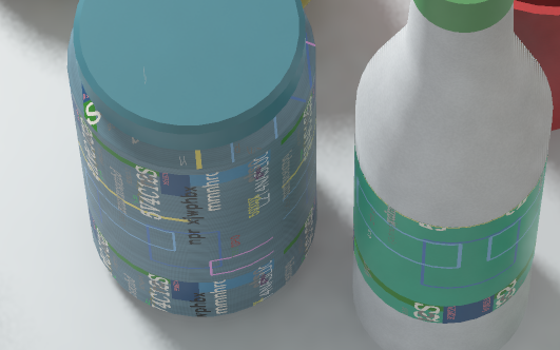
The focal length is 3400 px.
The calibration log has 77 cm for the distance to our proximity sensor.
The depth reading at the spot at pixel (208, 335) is 114.8 cm.
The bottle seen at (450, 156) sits 100.6 cm from the camera.
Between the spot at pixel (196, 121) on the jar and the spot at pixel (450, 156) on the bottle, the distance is 7.9 cm.
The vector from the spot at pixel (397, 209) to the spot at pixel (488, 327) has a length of 9.4 cm.
